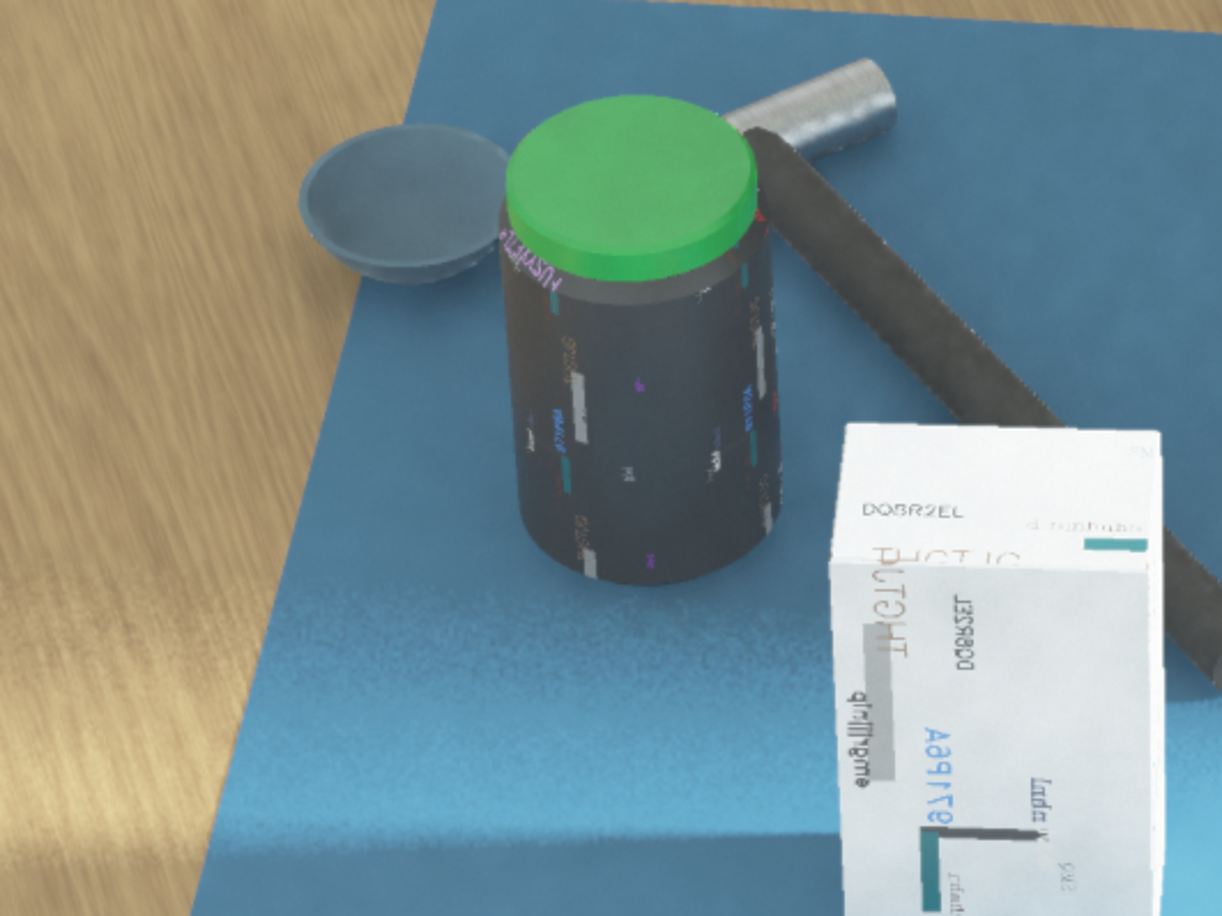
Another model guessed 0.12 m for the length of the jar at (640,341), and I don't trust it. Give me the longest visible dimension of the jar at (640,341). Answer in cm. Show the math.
Depth ≈ 289.9 cm
Endpoints: (624, 98), (661, 584)
Apparent size = √((661 − 624)² + (584 − 98)²) = 487 px
Focal length ≈ 8760 px
Physical size = depth × apparent size ÷ focal length = 289.9 × 487 ÷ 8760 = 16.1 cm
